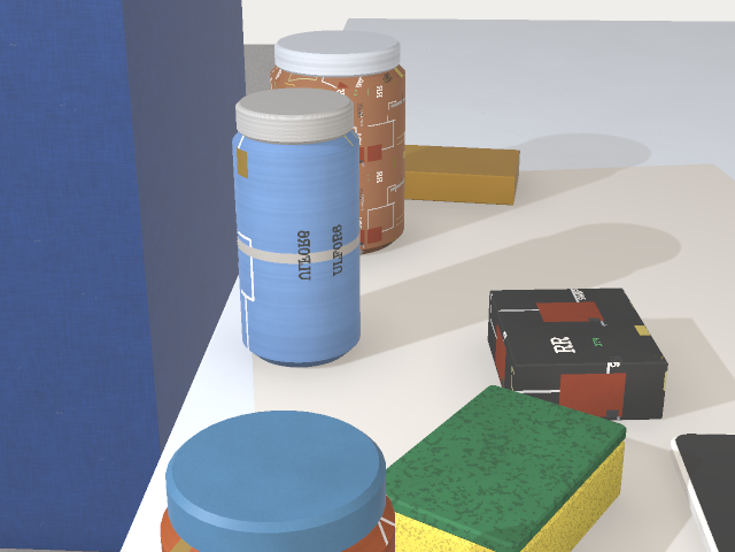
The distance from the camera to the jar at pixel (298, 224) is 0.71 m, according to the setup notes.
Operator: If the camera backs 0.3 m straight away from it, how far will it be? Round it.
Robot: 1.01 m.
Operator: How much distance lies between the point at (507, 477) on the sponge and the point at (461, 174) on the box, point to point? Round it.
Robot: 0.53 m.
